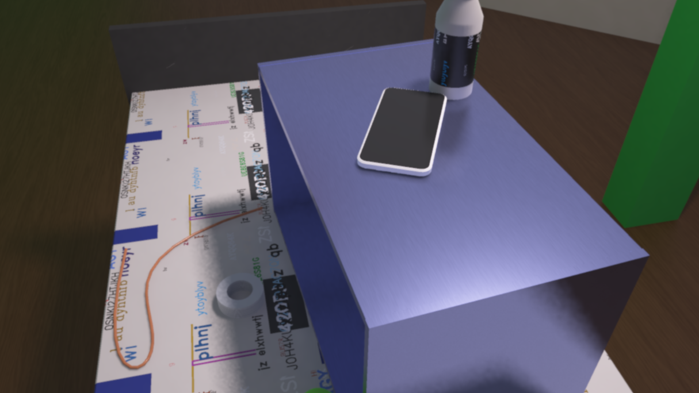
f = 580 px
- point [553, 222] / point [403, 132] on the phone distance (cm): 17.3
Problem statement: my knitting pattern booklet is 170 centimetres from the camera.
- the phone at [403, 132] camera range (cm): 58.5
